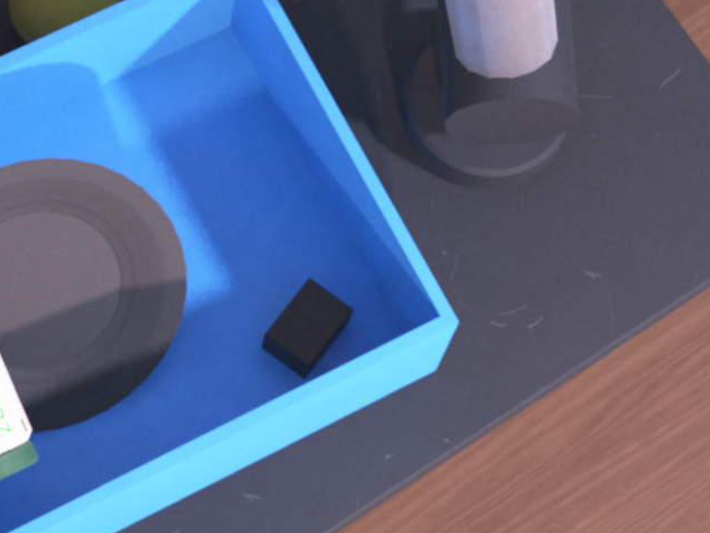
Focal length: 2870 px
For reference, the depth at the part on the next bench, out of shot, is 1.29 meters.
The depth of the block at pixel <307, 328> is 1.97 meters.
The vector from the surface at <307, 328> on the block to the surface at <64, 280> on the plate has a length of 0.17 meters.
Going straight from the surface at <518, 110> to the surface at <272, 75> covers 0.19 meters.
